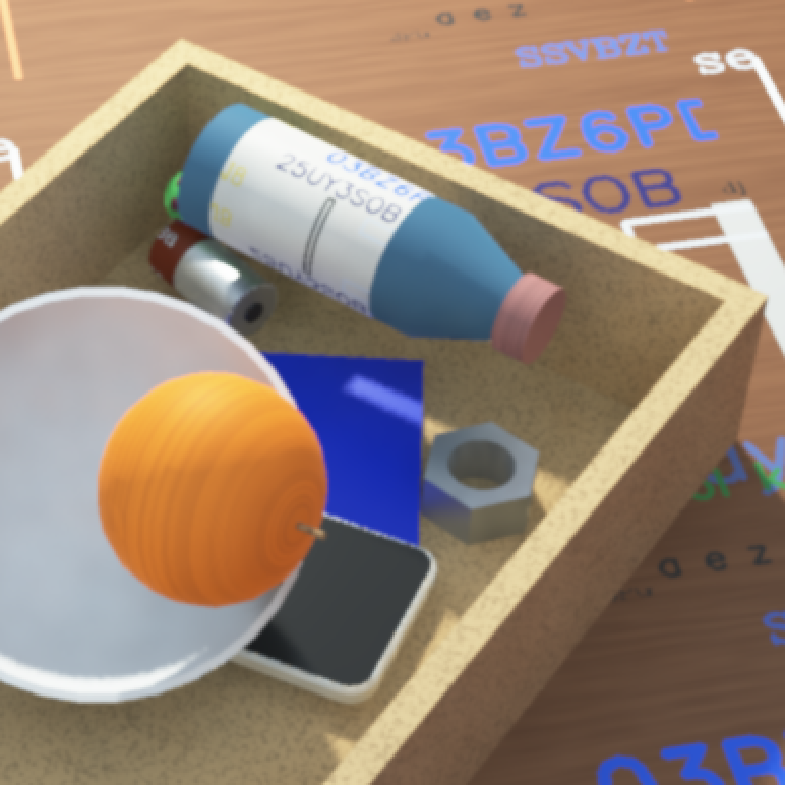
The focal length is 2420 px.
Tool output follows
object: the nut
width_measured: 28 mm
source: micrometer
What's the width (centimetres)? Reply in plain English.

Using the given value, 2.8 cm.

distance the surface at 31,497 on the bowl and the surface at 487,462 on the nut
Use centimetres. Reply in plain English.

It comes to 12.4 cm.

